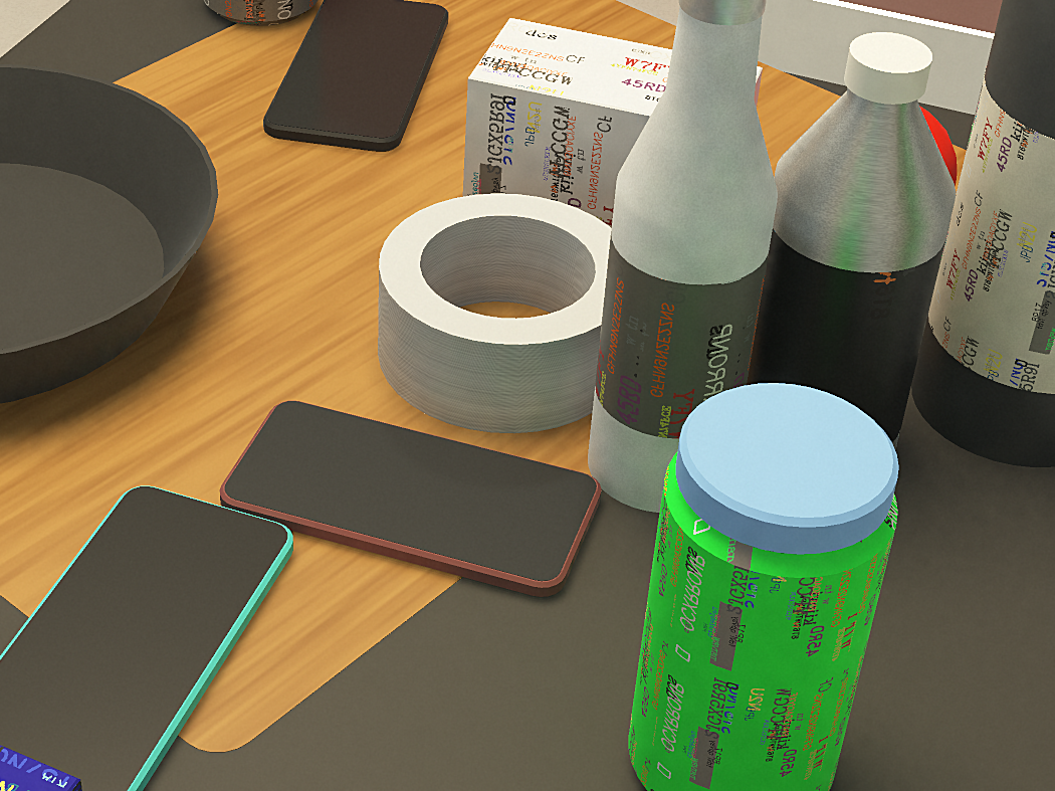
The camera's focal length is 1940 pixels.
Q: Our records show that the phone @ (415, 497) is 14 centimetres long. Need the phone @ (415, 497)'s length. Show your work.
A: Physical size = 14.0 cm, as given
No estimate is needed, so the answer is 14.0 cm.
